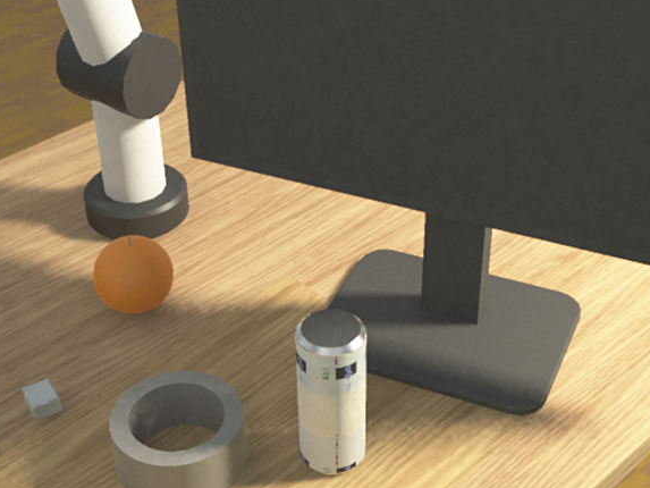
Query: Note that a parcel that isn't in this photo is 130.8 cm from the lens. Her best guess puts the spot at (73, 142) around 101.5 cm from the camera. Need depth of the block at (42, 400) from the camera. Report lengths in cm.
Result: It's about 98.4 cm away.
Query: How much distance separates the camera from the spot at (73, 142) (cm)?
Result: Its depth is about 135.1 cm.
